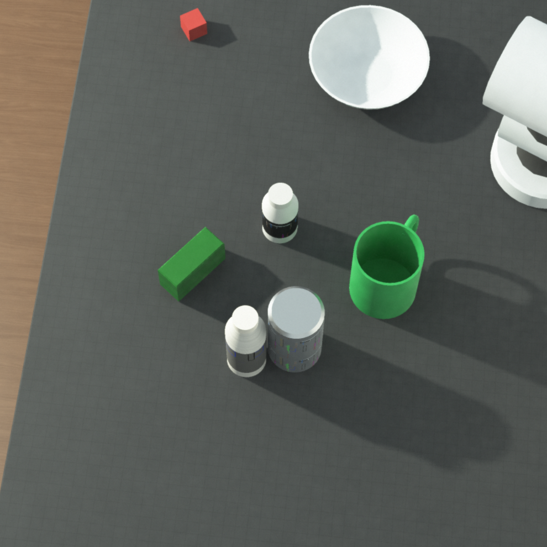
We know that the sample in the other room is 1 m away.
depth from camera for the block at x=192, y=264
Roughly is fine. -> 1.8 m
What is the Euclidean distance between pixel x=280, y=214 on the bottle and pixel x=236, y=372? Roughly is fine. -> 0.2 m
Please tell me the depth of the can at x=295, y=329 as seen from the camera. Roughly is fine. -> 1.7 m
